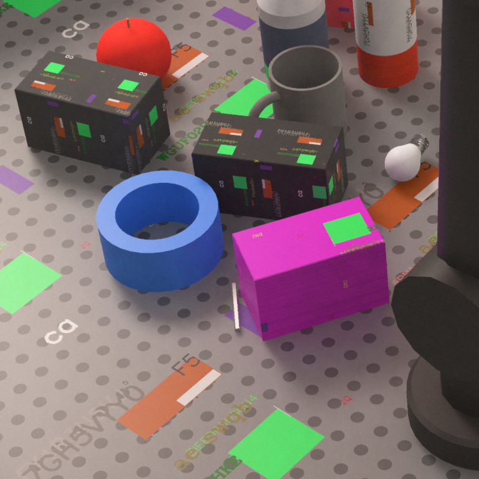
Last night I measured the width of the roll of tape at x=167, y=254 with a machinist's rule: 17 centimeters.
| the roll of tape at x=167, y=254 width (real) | 17 centimeters. |
